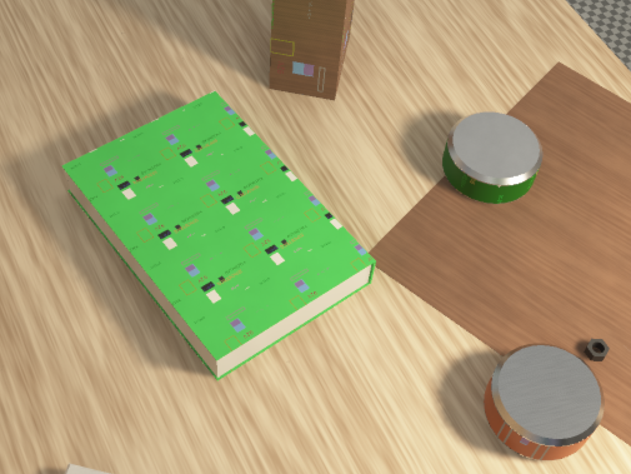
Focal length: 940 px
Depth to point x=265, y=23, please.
About 37.5 inches from the camera.
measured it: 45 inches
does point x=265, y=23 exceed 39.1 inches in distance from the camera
yes
